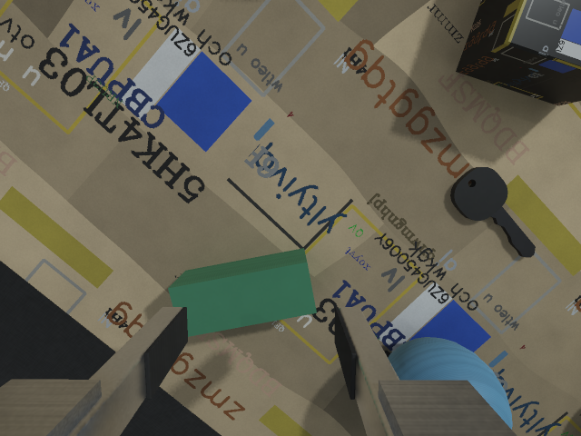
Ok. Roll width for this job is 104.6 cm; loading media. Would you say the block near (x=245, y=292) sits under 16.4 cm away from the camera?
yes
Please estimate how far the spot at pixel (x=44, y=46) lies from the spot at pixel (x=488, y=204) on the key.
approximately 23.3 cm
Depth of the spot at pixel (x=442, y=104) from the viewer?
approximately 15 cm
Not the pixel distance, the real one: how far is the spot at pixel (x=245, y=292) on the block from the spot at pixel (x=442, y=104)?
approximately 13.4 cm
